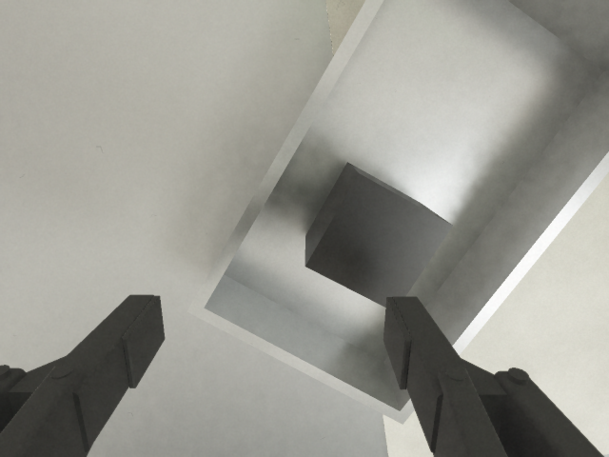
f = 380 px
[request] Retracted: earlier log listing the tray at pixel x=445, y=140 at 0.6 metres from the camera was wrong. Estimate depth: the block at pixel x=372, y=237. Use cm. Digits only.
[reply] 15.5
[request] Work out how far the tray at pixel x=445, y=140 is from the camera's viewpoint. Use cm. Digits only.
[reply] 18.7
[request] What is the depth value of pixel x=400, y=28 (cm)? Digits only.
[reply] 17.4
